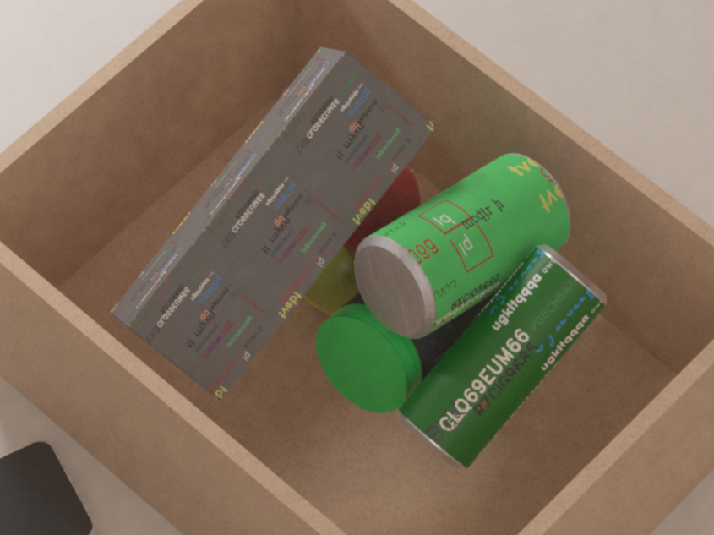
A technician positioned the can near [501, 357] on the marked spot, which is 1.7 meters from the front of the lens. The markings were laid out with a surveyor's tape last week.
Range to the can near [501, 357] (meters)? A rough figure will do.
1.7 meters
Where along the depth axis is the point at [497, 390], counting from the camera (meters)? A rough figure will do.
1.7 meters
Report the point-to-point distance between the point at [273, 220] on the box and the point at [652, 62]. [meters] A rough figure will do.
0.4 meters
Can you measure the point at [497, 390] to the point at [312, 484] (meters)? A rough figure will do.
0.2 meters
